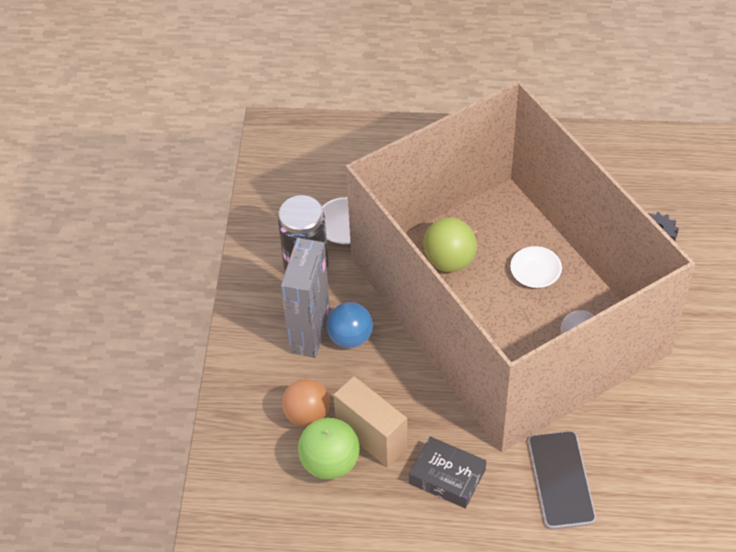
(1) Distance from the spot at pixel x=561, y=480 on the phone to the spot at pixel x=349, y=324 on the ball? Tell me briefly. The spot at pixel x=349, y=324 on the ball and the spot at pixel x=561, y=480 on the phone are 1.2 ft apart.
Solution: Straight line: 1.2 ft.
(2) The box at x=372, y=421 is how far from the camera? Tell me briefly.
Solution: 6.2 ft.
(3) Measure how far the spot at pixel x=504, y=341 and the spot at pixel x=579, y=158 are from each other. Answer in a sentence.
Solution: I get 0.9 ft.
